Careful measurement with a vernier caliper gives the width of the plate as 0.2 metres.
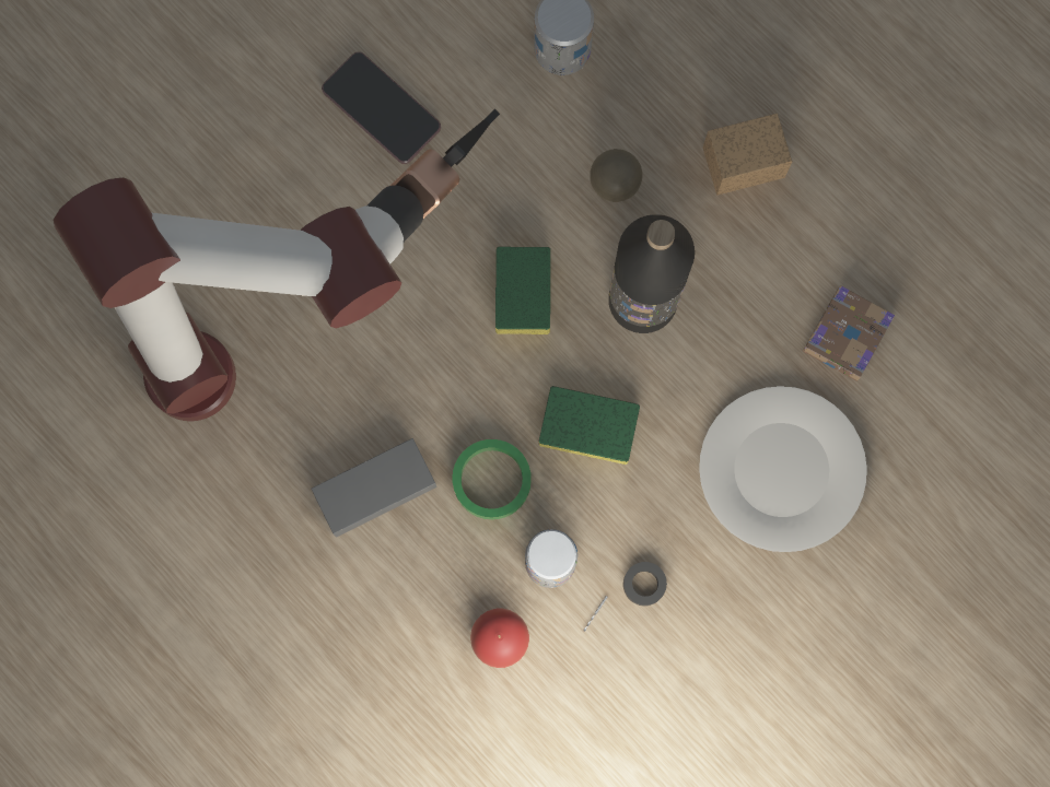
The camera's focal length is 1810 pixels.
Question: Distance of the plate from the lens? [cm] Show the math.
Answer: Physical size = 20.0 cm (your figure)
Edges: (723, 410), (842, 528)
Size in the image = √((842 - 723)² + (528 - 410)²) = 168 px
Distance = focal length × physical size / size in the image = 1810 × 20.0 / 168 = 215.5 cm
